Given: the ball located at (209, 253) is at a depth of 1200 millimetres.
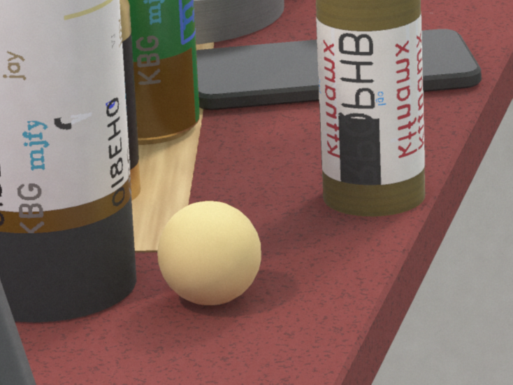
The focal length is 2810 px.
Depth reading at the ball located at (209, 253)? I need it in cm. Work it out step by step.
Distance from the camera = 120.0 cm, as given
There's nothing to calculate: the depth is 120.0 cm.
